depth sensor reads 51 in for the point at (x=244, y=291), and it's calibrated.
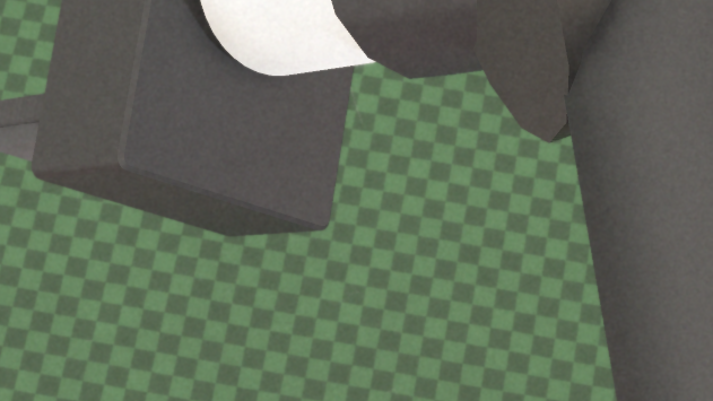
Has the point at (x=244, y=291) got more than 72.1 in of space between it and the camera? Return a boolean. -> false
